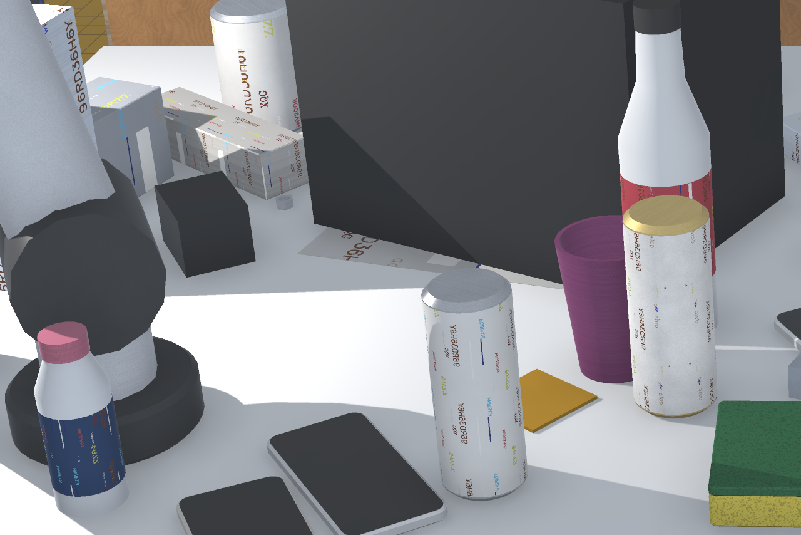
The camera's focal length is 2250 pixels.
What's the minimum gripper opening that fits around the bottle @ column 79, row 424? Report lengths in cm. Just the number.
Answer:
5
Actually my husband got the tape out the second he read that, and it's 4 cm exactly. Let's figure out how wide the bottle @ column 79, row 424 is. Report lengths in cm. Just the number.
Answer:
4
